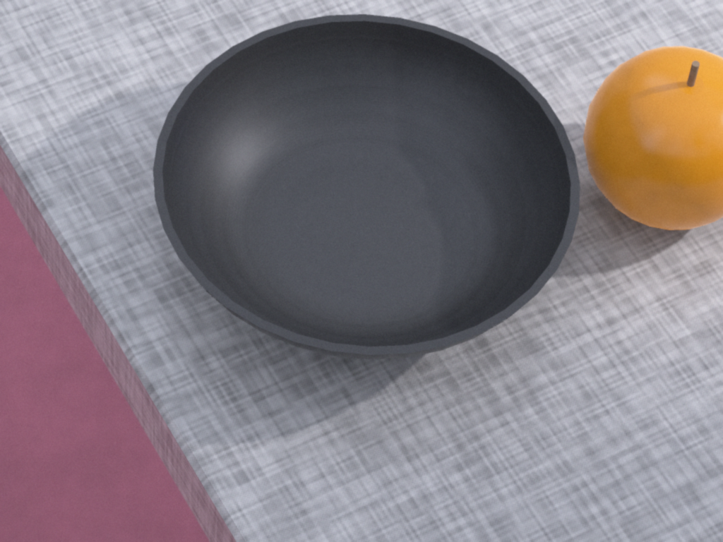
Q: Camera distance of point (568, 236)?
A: 836 millimetres or so.
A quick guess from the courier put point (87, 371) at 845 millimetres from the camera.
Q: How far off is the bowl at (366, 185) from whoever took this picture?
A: The camera is 879 millimetres from the bowl at (366, 185).
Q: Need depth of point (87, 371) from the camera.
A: 1675 millimetres, roughly.
